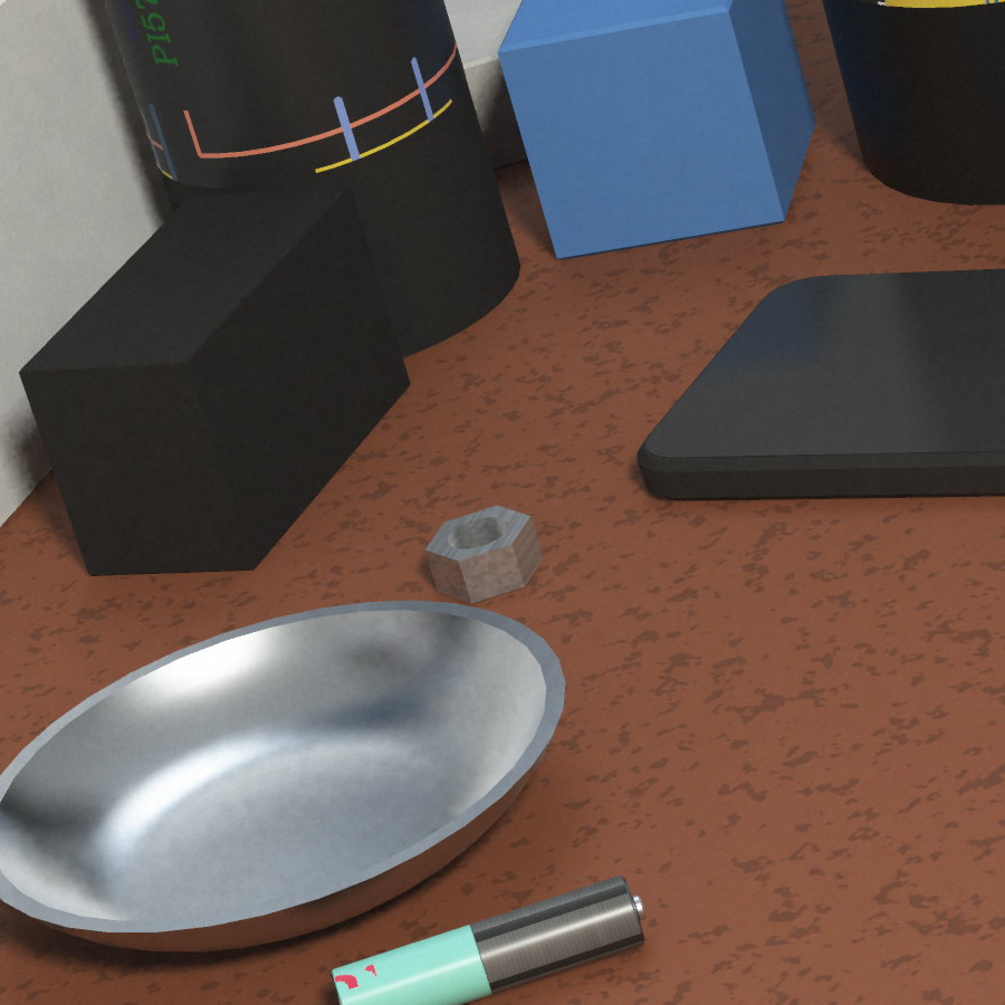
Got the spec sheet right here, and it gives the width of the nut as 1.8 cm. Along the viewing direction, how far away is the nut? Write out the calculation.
Physical size = 1.8 cm (from the question)
Edges: (431, 571), (536, 538)
Apparent size = √((536 − 431)² + (571 − 538)²) = 110 px
Focal length ≈ 4910 px
Distance = focal length × physical size ÷ apparent size = 4910 × 1.8 ÷ 110 = 80.3 cm
